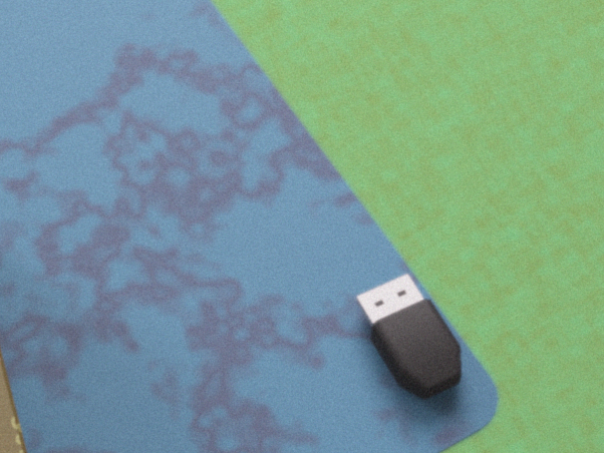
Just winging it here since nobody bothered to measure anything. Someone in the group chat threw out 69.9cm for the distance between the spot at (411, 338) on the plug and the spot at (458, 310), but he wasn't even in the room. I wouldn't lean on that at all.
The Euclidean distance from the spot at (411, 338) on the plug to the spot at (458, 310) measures 88.4cm.
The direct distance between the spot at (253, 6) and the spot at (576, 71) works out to 24.9cm.
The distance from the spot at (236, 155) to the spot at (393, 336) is 7cm.
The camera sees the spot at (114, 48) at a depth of 51.2cm.
